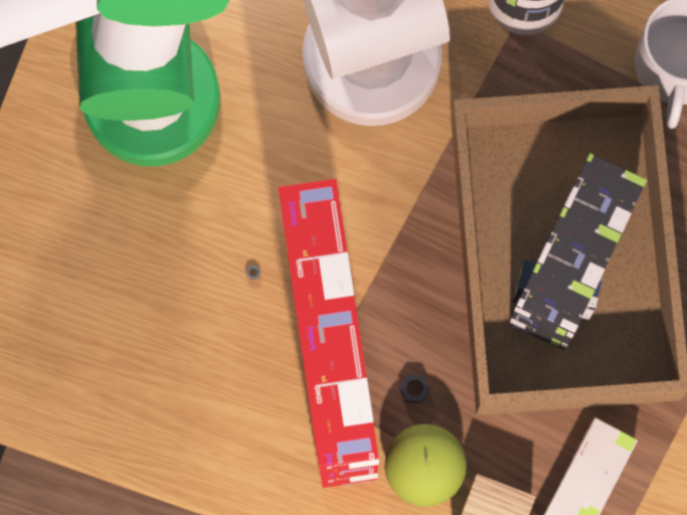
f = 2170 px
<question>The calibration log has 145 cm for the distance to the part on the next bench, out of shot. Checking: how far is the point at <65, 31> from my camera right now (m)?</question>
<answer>About 2.21 m.</answer>
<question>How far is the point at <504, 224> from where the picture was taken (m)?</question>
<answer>About 2.16 m.</answer>
